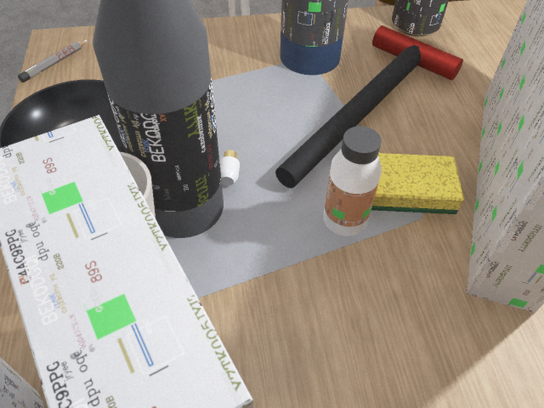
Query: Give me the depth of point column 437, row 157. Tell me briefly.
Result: Roughly 49.7 cm.
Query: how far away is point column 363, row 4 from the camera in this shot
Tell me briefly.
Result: 218.6 cm, roughly.
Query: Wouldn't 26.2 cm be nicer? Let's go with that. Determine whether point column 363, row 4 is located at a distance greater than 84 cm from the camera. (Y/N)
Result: Y
